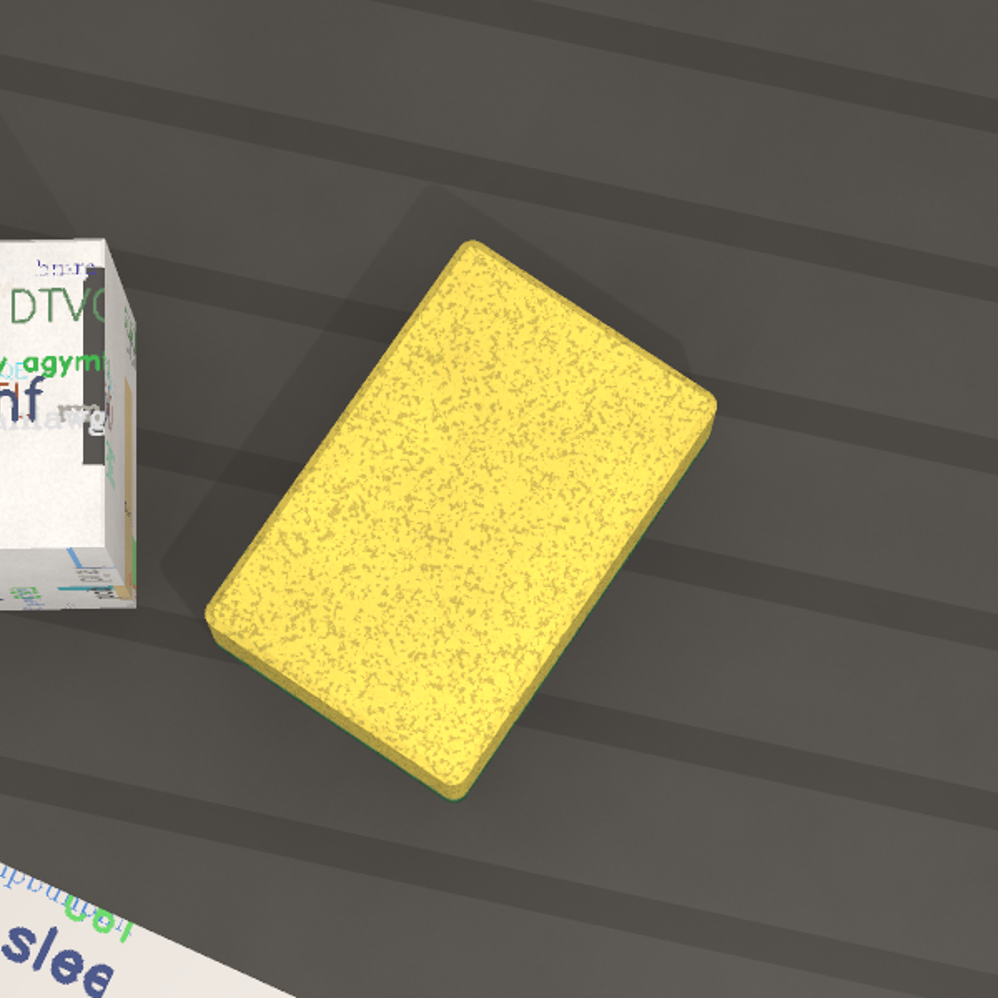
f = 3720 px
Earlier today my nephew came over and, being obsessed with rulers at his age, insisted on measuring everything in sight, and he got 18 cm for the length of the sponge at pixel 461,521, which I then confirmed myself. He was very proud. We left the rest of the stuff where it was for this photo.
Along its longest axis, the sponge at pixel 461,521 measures 18 cm.
